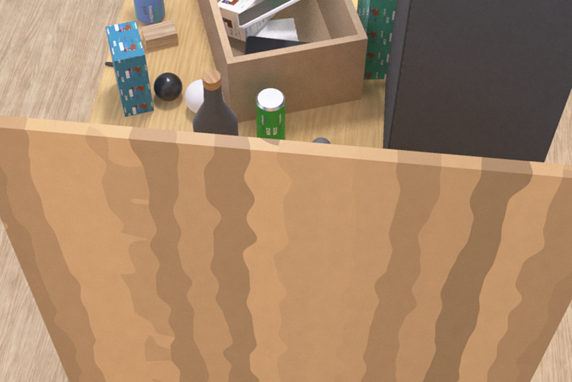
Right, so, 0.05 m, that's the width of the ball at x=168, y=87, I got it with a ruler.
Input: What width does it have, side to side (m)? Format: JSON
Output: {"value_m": 0.05}
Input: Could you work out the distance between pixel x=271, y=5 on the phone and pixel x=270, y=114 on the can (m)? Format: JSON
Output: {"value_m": 0.22}
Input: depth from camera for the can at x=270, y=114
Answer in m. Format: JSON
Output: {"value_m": 1.51}
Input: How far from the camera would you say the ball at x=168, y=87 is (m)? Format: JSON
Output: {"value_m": 1.64}
